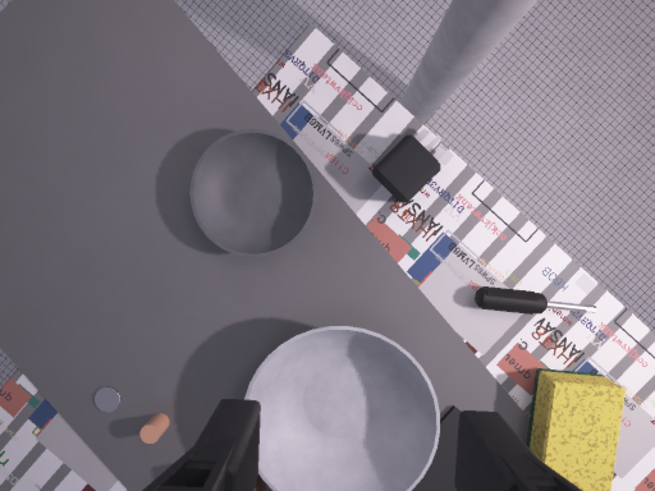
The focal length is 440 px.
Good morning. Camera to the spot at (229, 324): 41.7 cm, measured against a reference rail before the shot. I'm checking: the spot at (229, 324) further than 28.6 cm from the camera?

Yes

